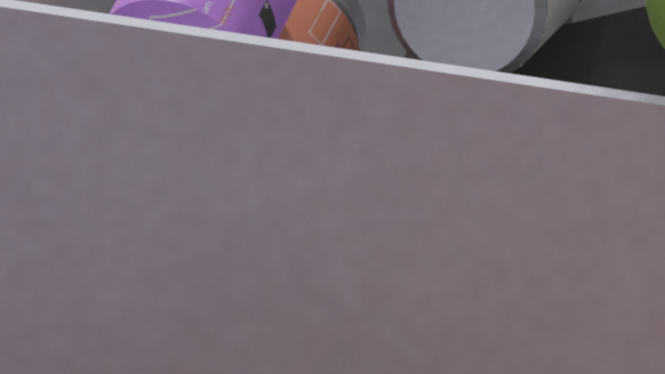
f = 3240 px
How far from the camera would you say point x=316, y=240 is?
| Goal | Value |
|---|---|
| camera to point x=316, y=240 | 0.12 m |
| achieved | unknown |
1.224 m
